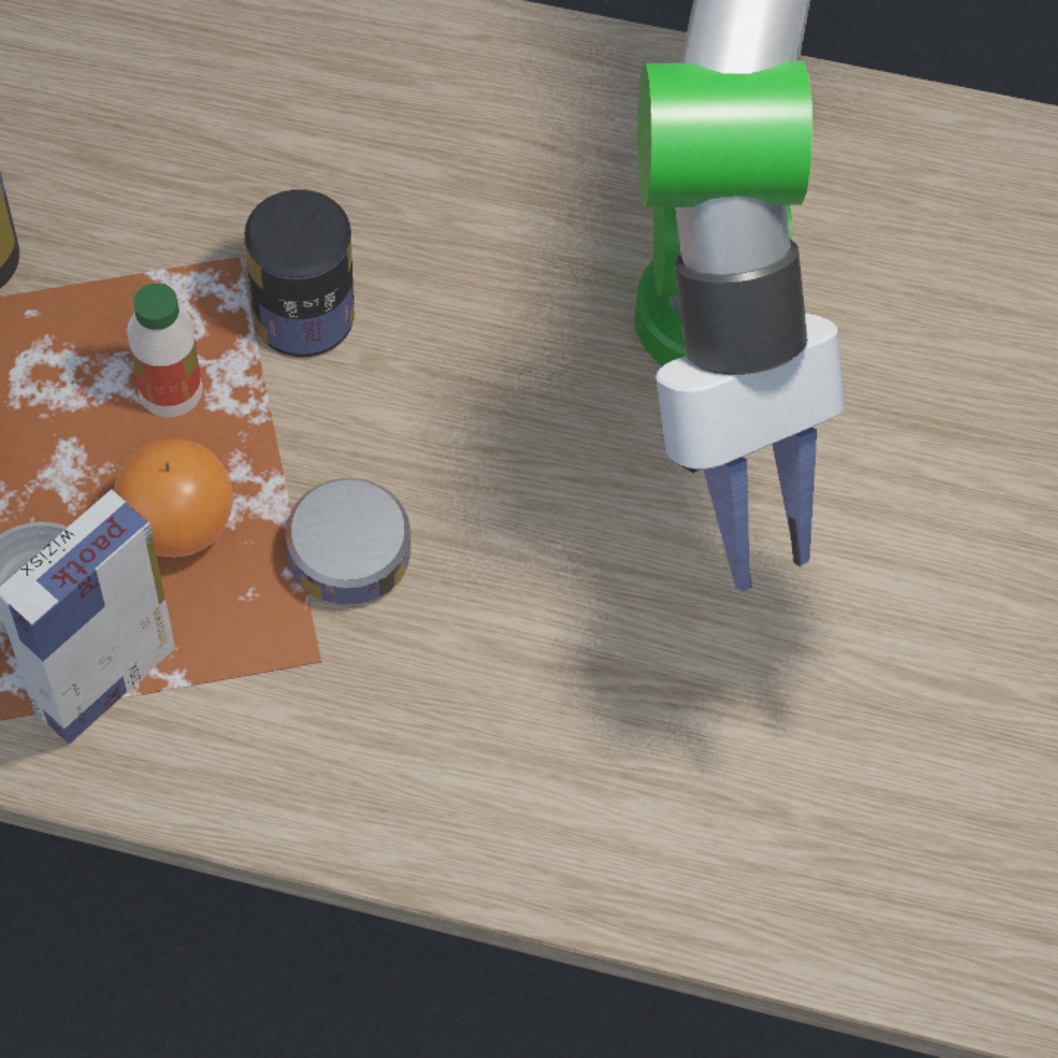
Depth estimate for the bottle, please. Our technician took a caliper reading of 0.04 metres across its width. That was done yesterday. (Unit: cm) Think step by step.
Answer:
True span = 4.0 cm (your figure)
Edge pixels: (131, 355), (194, 344)
Span in pixels = √((194 - 131)² + (355 - 344)²) = 64 px
Focal length ≈ 2440 px
Depth = focal length · true span / span in pixels = 2440 · 4.0 / 64 = 152.5 cm
